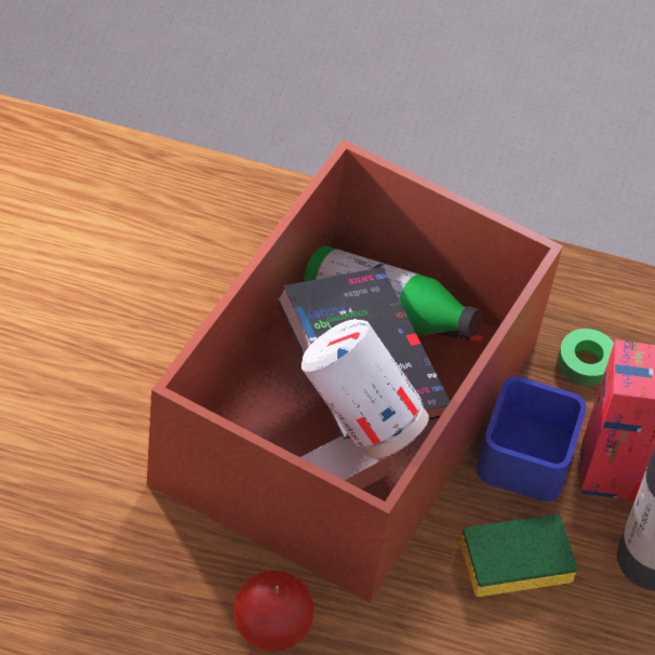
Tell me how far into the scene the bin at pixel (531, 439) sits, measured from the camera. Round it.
2.4 m
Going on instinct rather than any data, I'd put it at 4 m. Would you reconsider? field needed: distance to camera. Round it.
2.4 m
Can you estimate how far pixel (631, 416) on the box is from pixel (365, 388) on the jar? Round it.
0.3 m
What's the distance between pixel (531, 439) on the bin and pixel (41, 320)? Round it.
0.5 m
